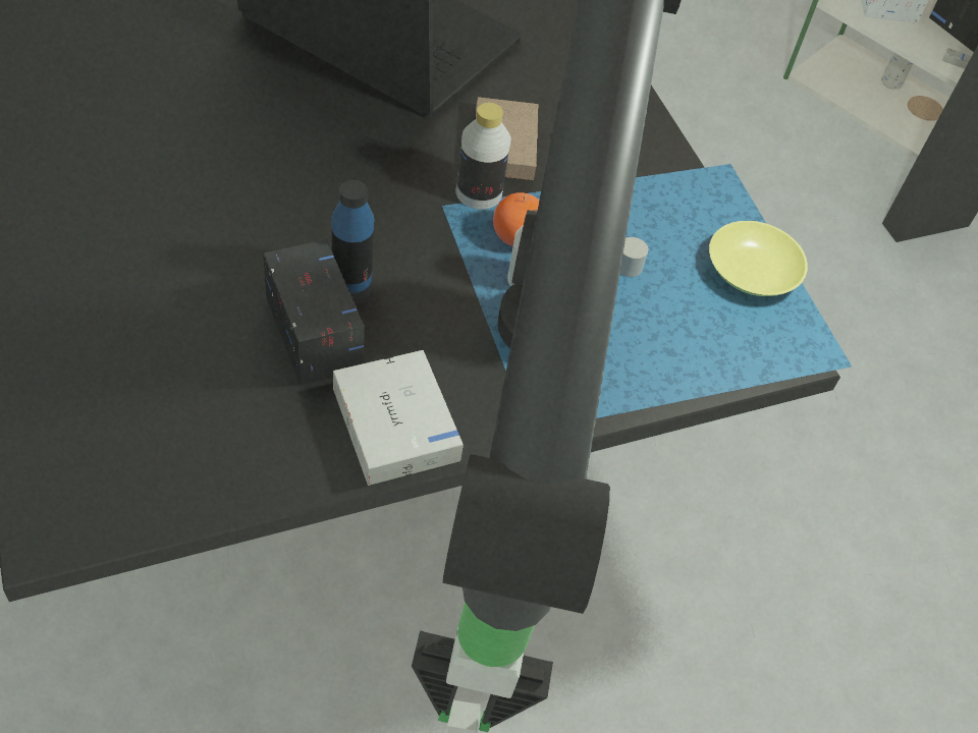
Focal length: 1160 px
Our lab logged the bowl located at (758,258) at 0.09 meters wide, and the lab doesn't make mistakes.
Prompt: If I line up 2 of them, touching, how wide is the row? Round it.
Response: 0.18 meters.

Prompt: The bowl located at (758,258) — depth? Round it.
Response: About 1.08 meters.

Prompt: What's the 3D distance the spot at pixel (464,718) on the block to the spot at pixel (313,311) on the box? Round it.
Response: About 0.36 meters.

